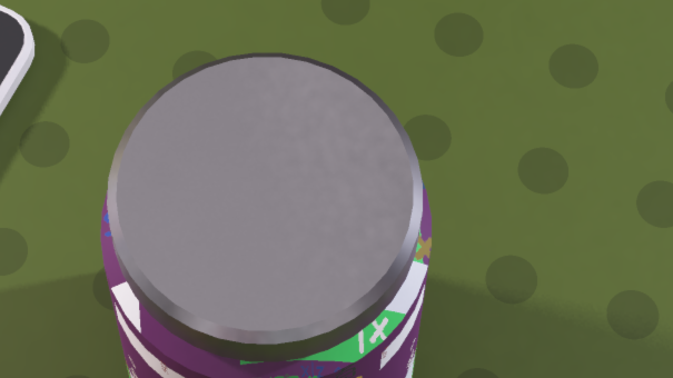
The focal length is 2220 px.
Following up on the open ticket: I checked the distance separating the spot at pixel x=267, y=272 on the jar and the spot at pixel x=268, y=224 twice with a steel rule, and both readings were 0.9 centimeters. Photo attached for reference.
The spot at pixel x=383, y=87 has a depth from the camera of 50.5 centimeters.
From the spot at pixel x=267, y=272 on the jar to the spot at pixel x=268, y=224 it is 0.9 centimeters.
